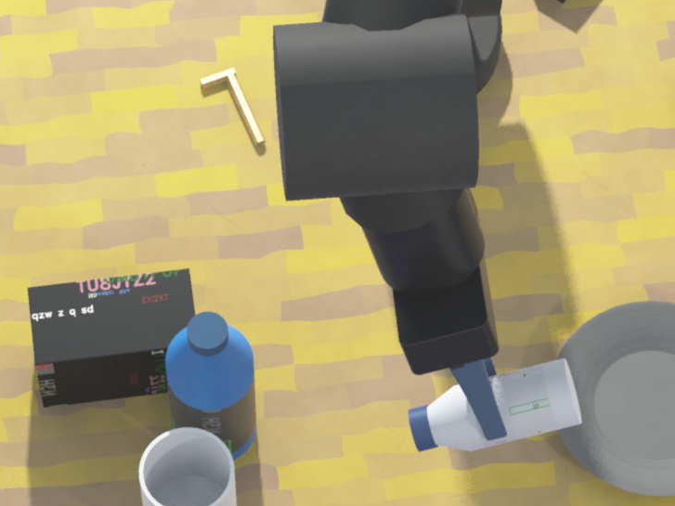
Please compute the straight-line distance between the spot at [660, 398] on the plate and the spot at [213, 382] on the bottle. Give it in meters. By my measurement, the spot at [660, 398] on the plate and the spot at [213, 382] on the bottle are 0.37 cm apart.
Roughly 0.37 meters. The 0.37 cm figure must have the wrong number or unit.
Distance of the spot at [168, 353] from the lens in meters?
Estimated at 2.19 meters.
